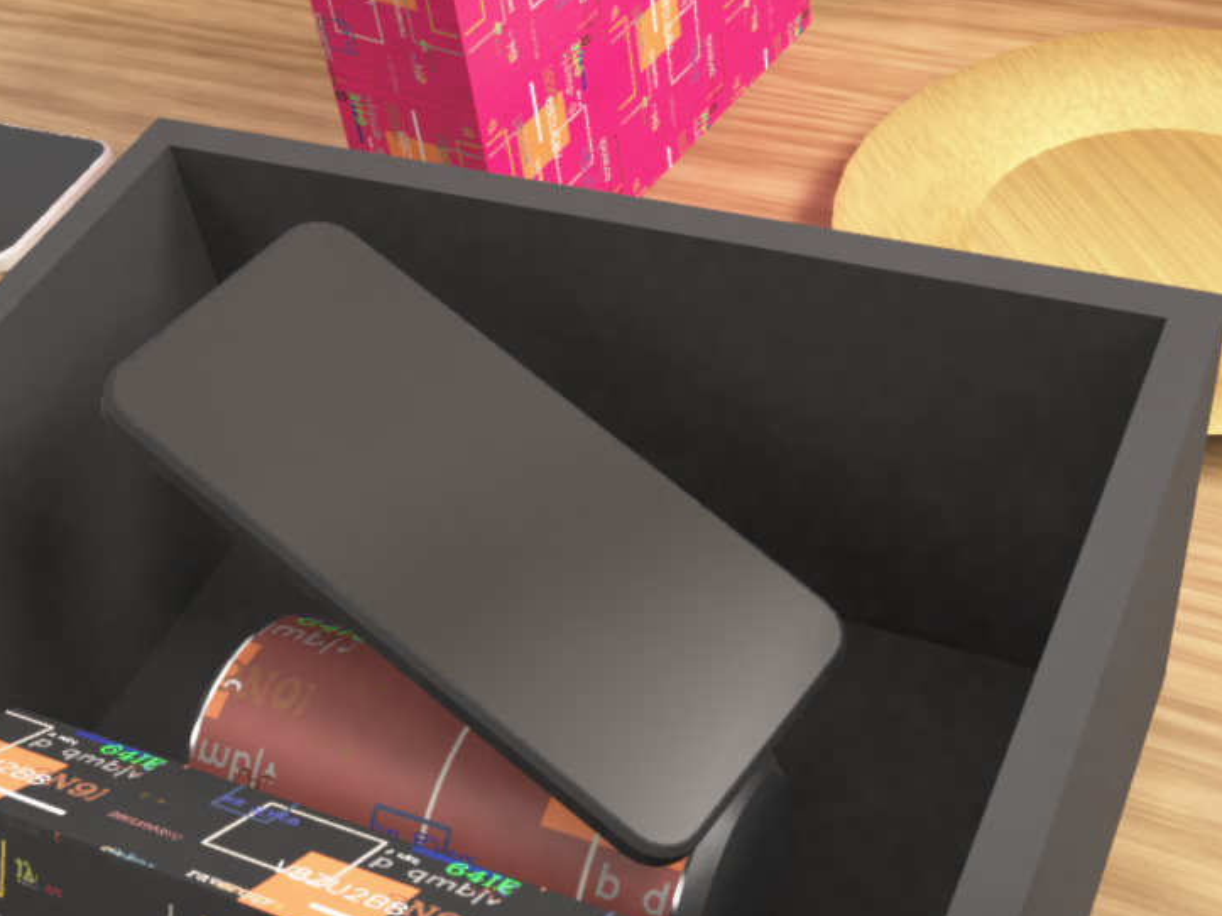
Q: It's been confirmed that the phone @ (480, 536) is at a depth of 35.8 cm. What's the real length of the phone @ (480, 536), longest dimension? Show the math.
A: Depth ~ 35.8 cm (given)
Edges: (203, 299), (763, 760)
Span in pixels = sqrt((763 - 203)**2 + (760 - 299)**2) = 725 px
Focal length ~ 1790 px
Actual span = depth * span in pixels / focal length = 35.8 * 725 / 1790 = 14.5 cm
